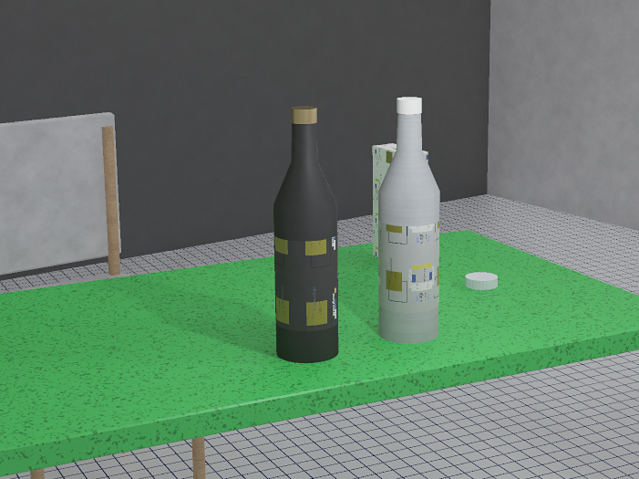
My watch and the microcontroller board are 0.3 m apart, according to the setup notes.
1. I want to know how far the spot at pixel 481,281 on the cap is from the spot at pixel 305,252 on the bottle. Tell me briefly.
Approximately 0.4 m.
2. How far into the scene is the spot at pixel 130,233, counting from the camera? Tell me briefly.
Close to 5 m.
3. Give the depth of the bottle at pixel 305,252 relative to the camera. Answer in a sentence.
That's 1.5 m.
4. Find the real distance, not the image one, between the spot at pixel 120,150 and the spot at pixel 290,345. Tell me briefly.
Straight line: 3.5 m.
